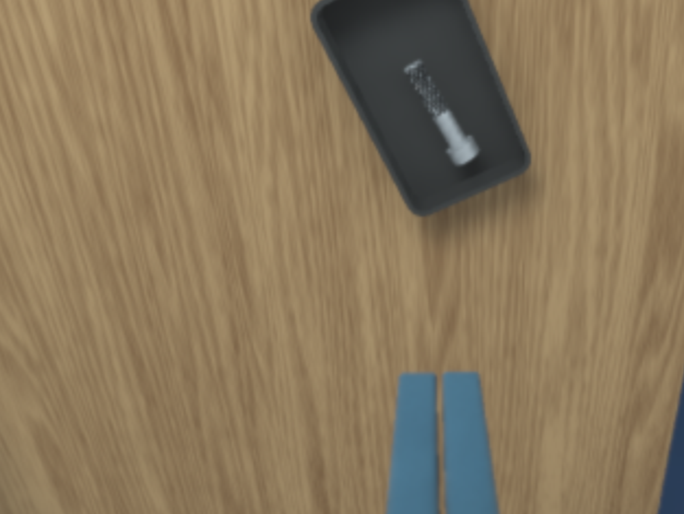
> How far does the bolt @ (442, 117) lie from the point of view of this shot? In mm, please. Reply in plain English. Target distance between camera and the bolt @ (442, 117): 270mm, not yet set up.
The bolt @ (442, 117) is at a depth of 337 millimetres.
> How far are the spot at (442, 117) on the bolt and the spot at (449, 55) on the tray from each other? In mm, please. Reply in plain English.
The Euclidean distance from the spot at (442, 117) on the bolt to the spot at (449, 55) on the tray measures 30 millimetres.
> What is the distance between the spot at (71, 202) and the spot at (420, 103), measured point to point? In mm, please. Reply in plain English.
Taking depth into account, the spot at (71, 202) and the spot at (420, 103) are 202 millimetres apart.
